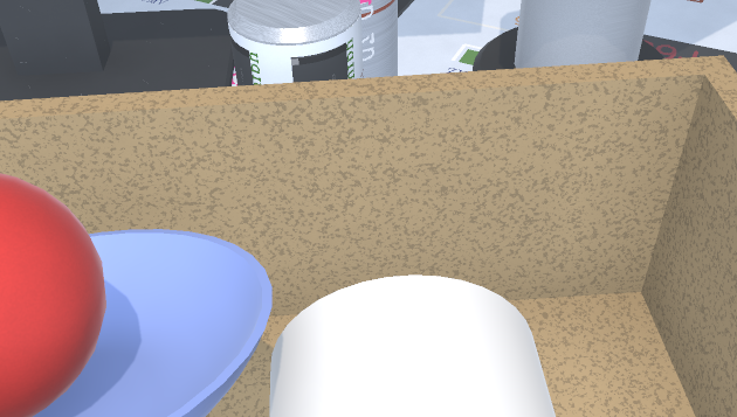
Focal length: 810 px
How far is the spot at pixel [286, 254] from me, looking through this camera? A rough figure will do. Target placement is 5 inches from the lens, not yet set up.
~13 inches
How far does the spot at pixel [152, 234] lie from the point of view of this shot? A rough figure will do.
~12 inches
